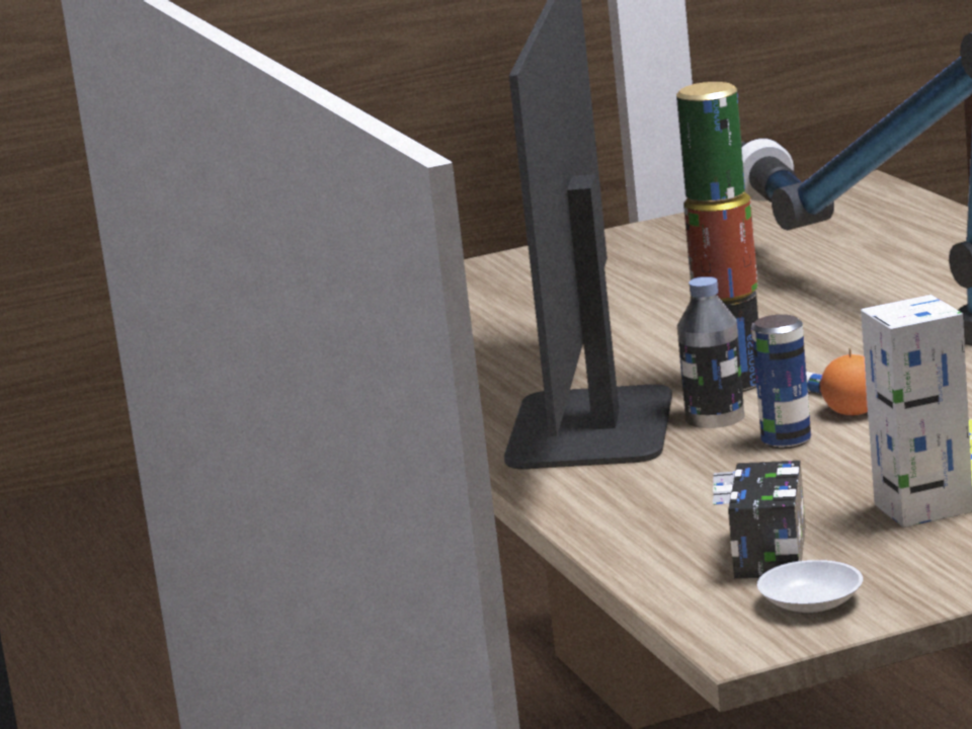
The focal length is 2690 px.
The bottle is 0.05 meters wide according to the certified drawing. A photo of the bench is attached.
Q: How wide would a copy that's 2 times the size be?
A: 0.1 meters
